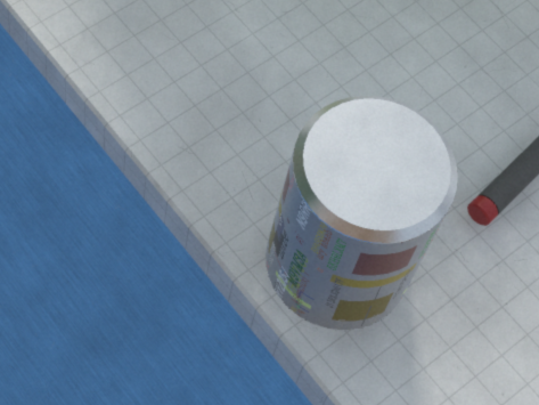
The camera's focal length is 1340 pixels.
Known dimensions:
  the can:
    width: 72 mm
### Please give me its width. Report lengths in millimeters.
72 mm

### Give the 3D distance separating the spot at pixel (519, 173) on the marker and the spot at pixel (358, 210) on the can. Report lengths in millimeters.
About 162 mm

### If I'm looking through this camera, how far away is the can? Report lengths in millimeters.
About 580 mm

